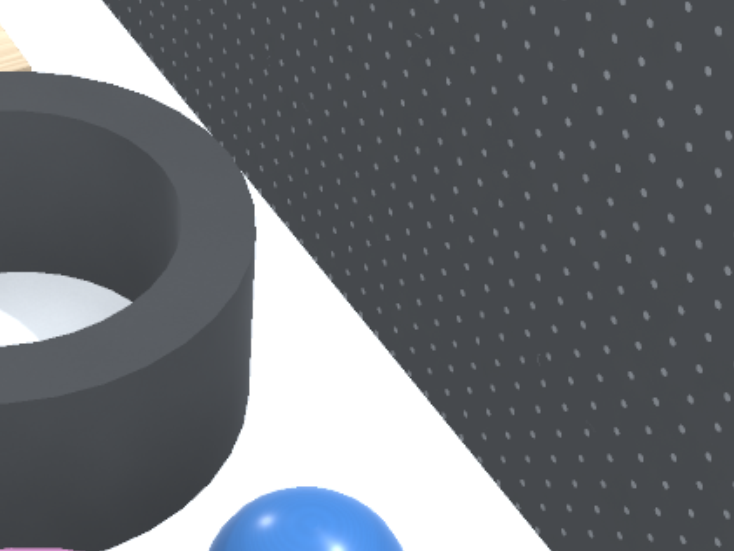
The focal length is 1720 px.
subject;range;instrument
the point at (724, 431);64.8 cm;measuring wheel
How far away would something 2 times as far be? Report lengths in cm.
129.6 cm

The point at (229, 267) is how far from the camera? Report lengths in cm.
approximately 28.1 cm

